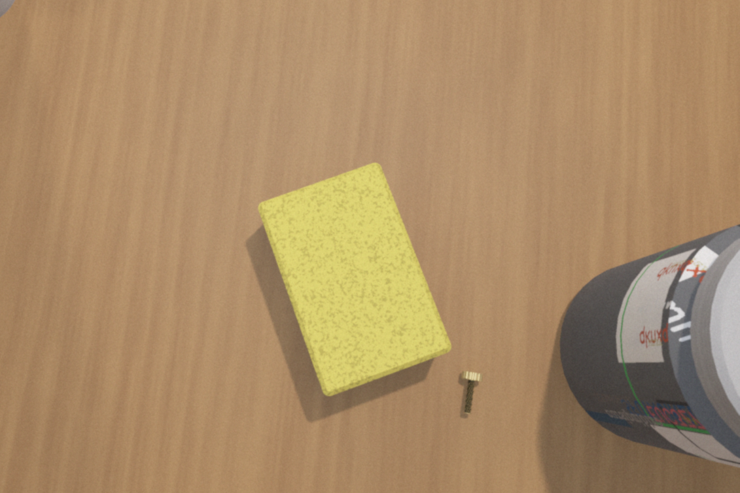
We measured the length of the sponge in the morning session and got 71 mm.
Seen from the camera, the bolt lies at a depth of 250 mm.
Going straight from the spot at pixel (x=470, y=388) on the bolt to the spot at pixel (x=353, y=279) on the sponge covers 63 mm.
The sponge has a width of 46 mm.
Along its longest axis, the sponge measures 71 mm.
